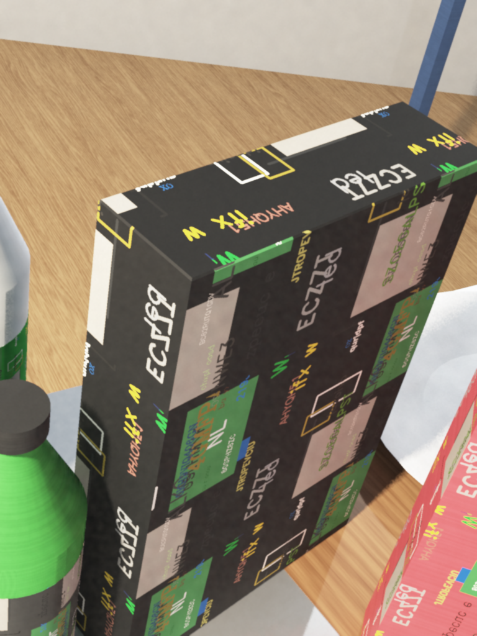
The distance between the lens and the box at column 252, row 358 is 16 in.
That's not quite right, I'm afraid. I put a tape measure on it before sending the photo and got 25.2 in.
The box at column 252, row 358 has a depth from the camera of 25.2 in.
